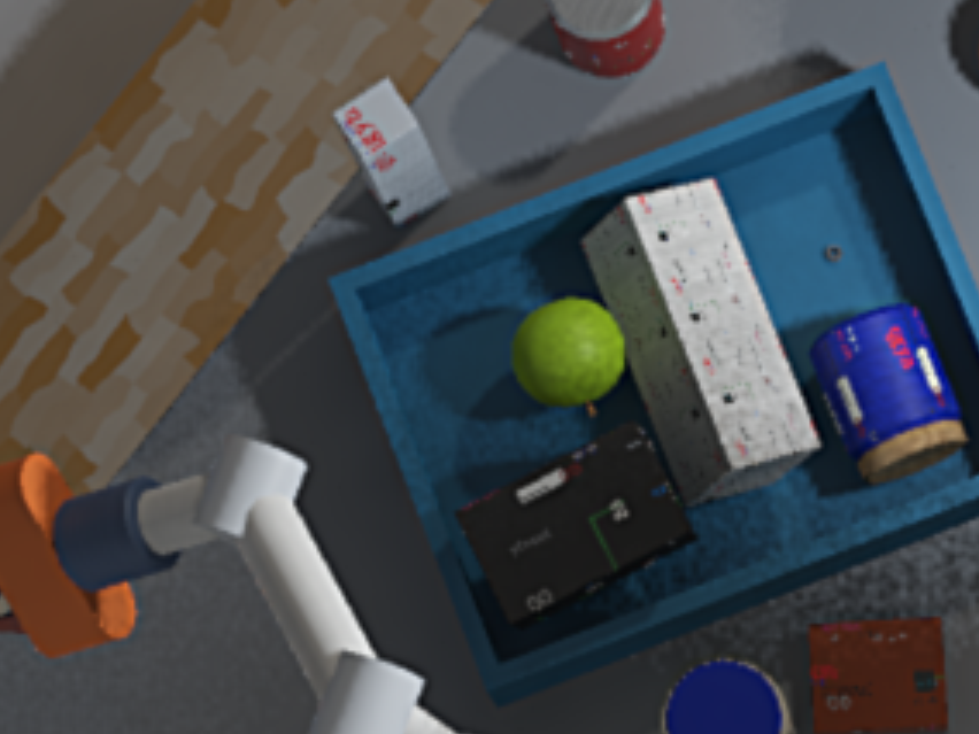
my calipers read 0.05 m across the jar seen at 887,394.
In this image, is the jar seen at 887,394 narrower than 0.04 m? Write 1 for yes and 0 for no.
0
